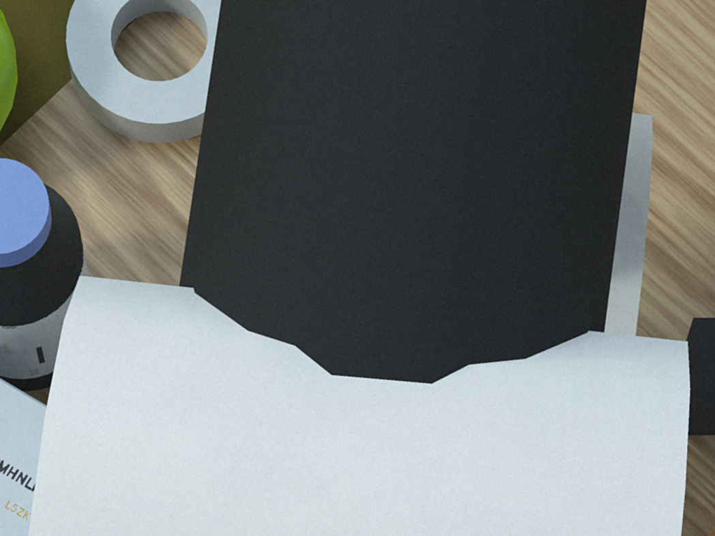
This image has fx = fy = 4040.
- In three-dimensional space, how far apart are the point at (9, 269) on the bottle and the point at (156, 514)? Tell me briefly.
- Somewhere around 510 millimetres.
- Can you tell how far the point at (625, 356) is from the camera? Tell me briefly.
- Approximately 740 millimetres.
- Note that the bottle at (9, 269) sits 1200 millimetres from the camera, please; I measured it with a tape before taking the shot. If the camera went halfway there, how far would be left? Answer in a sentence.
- That comes to 600 millimetres.
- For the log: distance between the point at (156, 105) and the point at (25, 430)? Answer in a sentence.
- I get 138 millimetres.
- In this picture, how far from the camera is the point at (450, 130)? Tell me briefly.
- Depth: 726 millimetres.
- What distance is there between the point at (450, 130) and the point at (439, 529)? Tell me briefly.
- Straight line: 74 millimetres.
